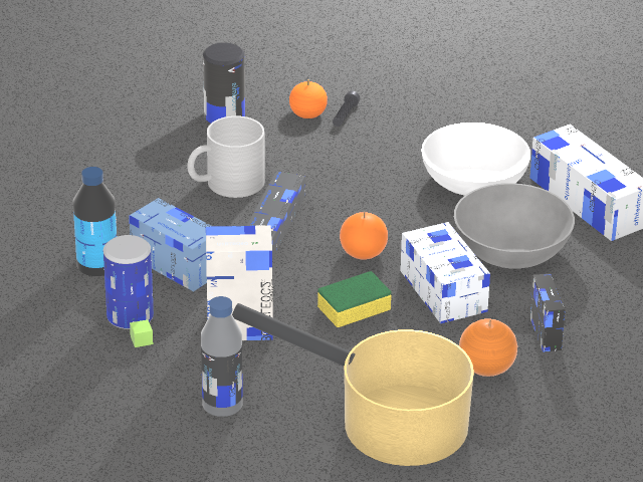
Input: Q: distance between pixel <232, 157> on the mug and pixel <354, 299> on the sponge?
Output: Around 0.35 m, point to point.
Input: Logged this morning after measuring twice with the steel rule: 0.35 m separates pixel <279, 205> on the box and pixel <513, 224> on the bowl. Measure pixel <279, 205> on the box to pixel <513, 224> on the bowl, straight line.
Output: From what you told me, 0.35 m.
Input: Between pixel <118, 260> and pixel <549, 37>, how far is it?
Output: Straight line: 1.06 m.
